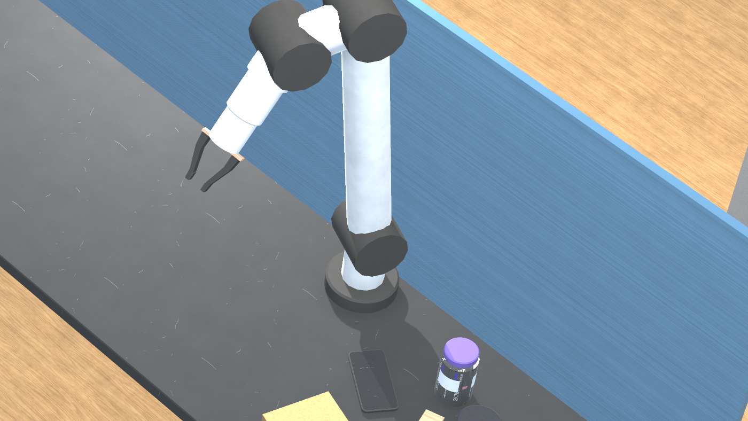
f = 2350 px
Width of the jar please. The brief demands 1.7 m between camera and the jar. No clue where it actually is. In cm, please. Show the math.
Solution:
Depth ≈ 418.3 cm
Opposite edges: (439, 367), (476, 376)
Apparent span = √((476 − 439)² + (376 − 367)²) = 38 px
Real span = depth × apparent span / focal length = 418.3 × 38 / 2350 = 6.8 cm
